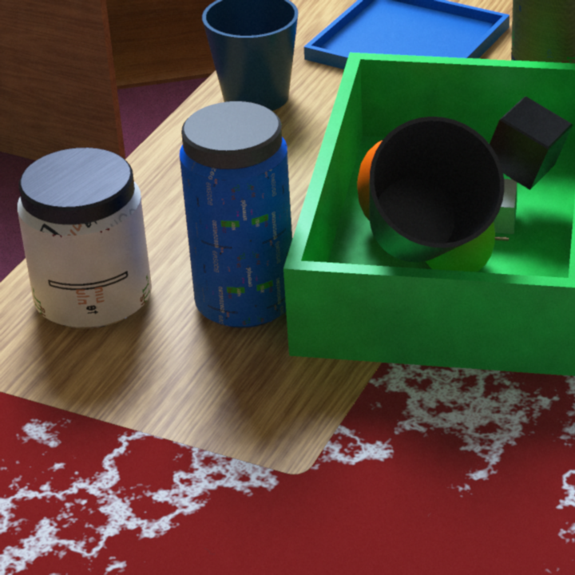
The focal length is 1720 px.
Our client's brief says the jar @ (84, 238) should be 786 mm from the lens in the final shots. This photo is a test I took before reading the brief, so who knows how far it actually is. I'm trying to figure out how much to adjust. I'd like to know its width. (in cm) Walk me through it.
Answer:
Distance from the camera ≈ 120.4 cm
Opposite edges: (24, 245), (144, 230)
Size in the image = √((144 − 24)² + (245 − 230)²) = 121 px
Actual size = distance from the camera × size in the image / focal length = 120.4 × 121 / 1720 = 8.5 cm
